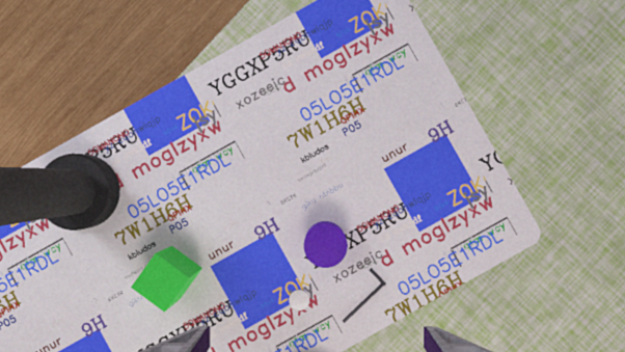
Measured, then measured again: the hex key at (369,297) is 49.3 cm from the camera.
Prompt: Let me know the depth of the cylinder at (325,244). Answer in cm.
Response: 46.7 cm

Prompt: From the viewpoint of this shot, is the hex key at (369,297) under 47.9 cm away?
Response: no

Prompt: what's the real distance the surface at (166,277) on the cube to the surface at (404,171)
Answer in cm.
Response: 32.4 cm

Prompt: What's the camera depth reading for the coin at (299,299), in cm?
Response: 49.7 cm

